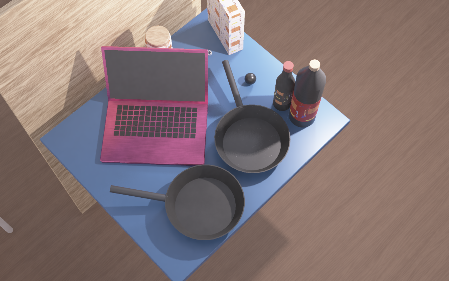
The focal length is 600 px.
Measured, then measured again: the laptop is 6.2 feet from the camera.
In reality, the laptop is 1 foot wide.
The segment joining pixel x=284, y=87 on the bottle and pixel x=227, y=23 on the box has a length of 0.9 feet.
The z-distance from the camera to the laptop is 6.2 feet.
